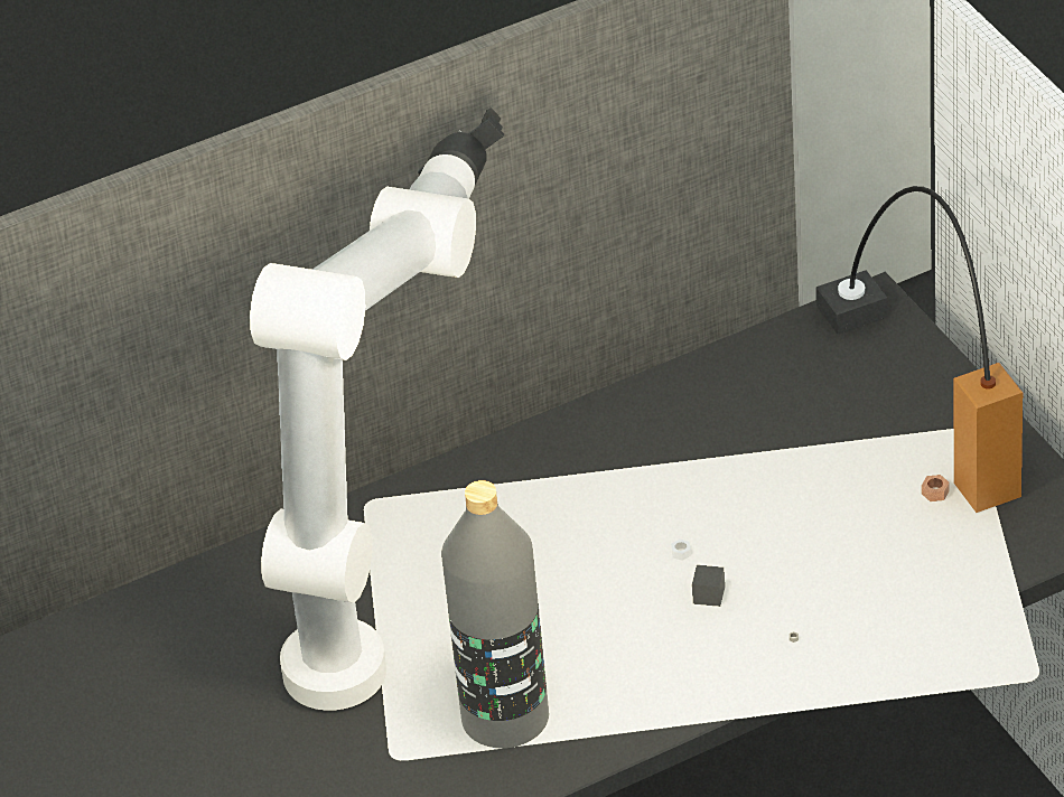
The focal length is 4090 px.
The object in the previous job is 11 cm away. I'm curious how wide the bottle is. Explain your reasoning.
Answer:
Depth ≈ 394.7 cm
Edges: (450, 619), (538, 610)
Size in pixels = √((538 - 450)² + (619 - 610)²) = 88 px
Physical size = depth × size in pixels / focal length = 394.7 × 88 / 4090 = 8.5 cm
